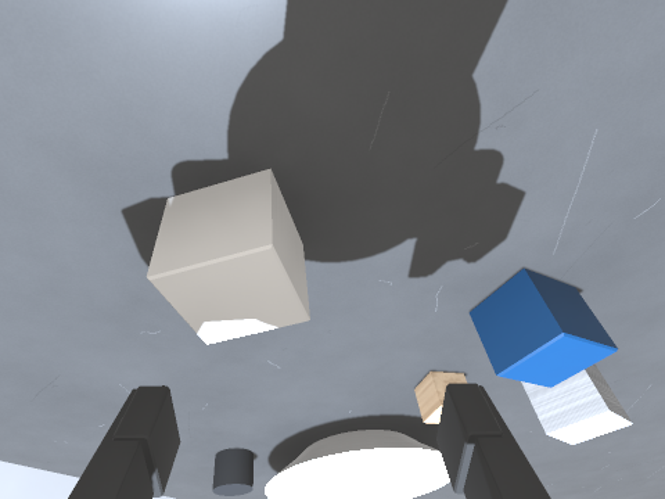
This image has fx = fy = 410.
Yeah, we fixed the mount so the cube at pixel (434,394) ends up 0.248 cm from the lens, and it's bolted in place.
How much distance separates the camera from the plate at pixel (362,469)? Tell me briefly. 0.368 m.
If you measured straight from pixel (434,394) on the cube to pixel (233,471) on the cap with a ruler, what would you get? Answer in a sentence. I get 0.165 m.
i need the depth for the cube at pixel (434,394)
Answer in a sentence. About 0.248 m, going by the photo. Is 0.248 cm a typo?
